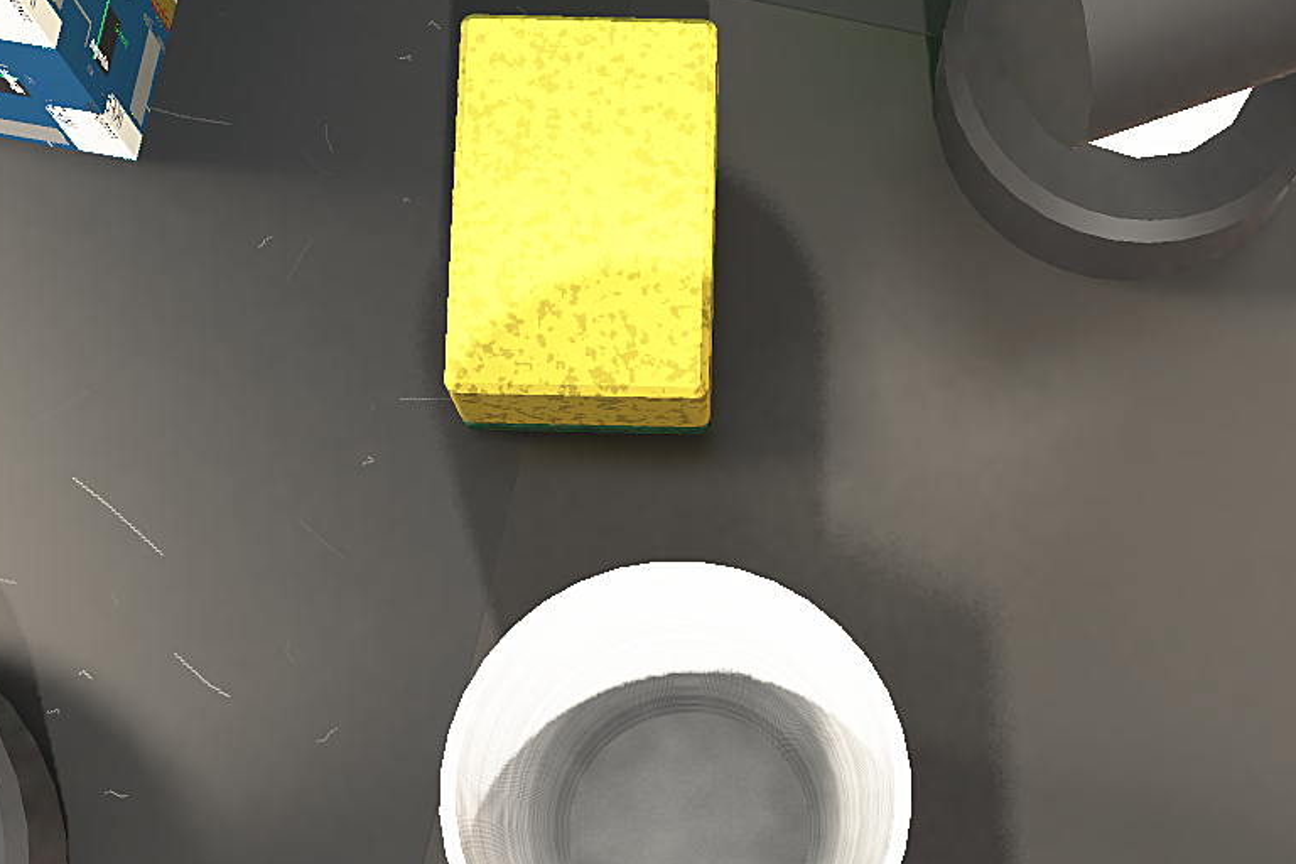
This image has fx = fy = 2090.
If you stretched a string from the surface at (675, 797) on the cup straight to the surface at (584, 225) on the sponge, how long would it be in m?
0.137m.
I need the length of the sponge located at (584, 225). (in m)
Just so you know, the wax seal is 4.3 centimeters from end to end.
0.099m.
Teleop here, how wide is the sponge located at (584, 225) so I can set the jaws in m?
0.062m.
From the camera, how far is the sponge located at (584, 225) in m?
0.493m.
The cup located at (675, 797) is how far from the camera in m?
0.5m.
